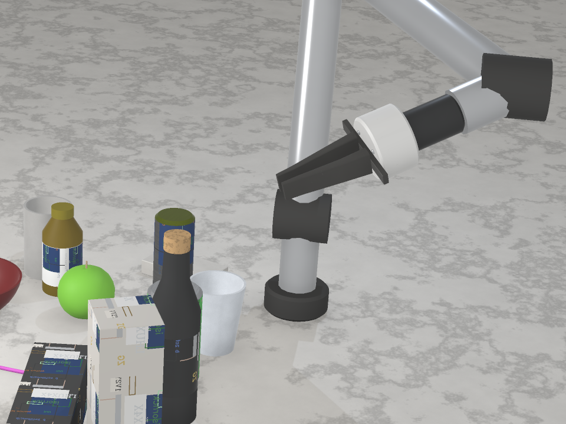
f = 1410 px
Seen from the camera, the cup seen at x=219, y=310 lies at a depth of 1.75 m.
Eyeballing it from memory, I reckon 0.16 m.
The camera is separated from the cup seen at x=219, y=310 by 1.75 m.
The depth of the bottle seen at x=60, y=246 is 1.88 m.
